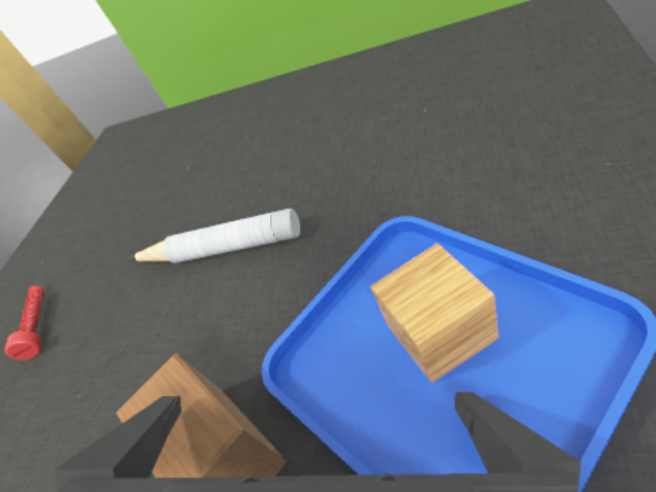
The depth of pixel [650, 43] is 162 cm.
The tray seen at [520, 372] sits 17 cm from the camera.
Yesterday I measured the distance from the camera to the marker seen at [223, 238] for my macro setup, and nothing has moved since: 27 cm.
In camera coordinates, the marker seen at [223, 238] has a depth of 27 cm.
